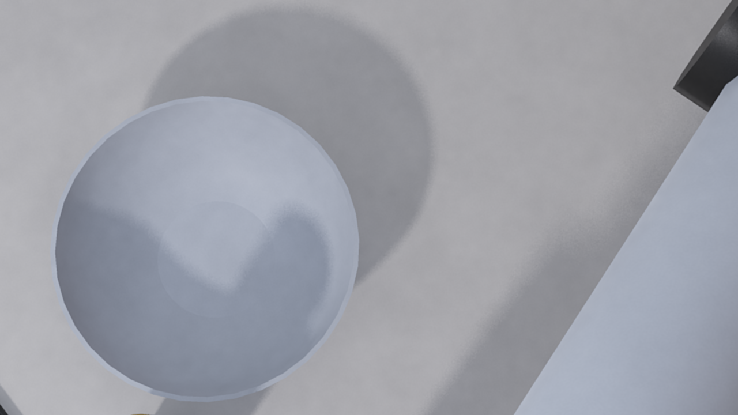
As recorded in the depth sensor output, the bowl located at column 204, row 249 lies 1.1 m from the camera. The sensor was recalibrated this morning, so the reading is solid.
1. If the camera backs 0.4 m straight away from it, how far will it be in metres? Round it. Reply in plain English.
That would be 1.5 m.
